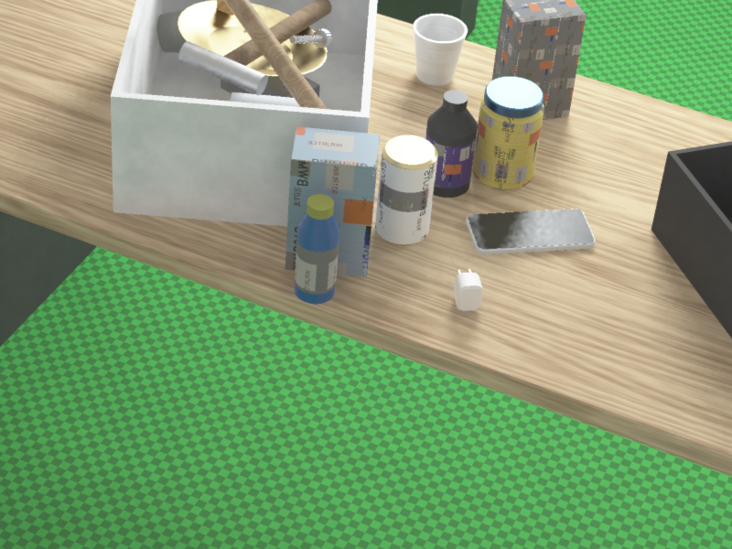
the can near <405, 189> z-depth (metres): 2.14
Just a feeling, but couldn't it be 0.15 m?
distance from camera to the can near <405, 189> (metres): 2.14
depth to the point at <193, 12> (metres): 2.34
